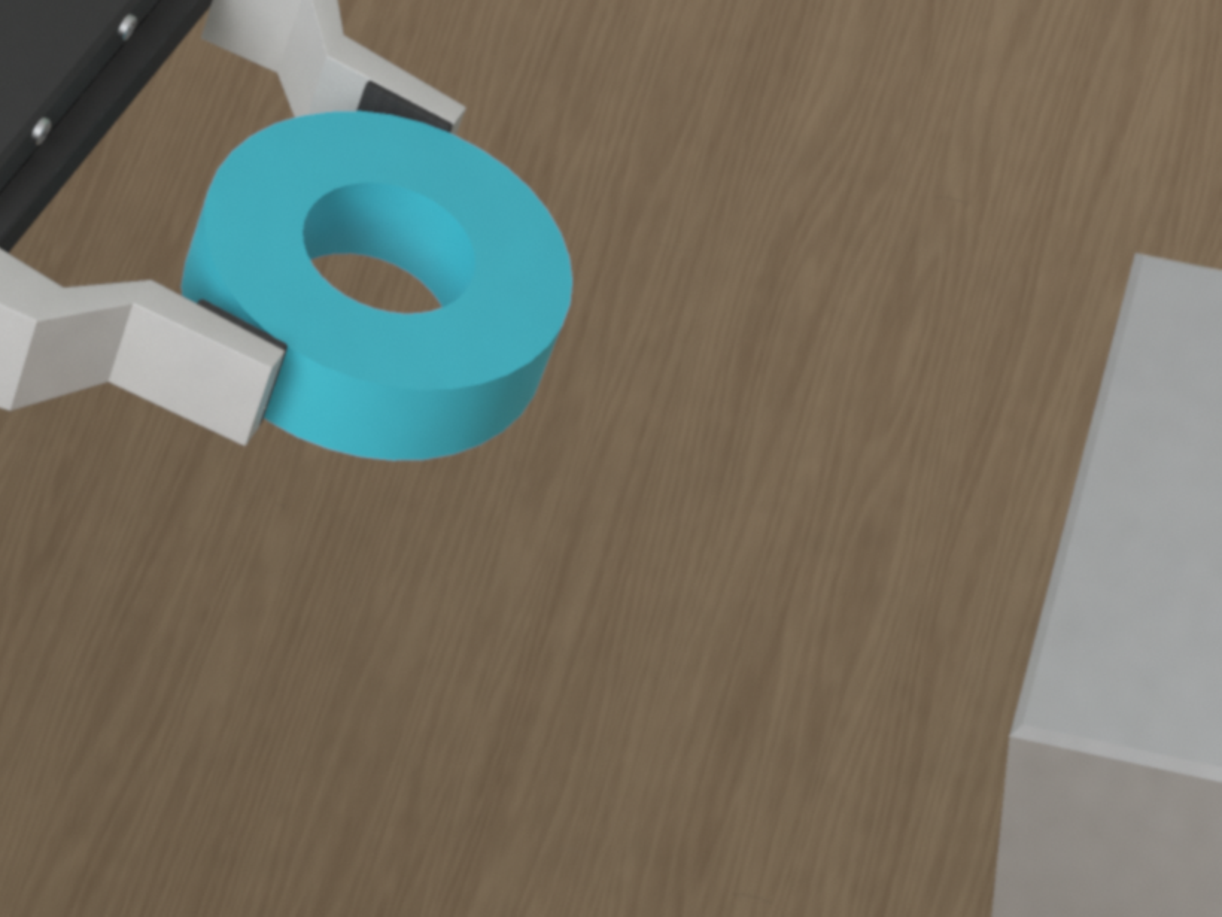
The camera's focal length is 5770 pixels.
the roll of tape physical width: 6.7 centimetres.
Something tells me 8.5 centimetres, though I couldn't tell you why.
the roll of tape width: 6.7 centimetres.
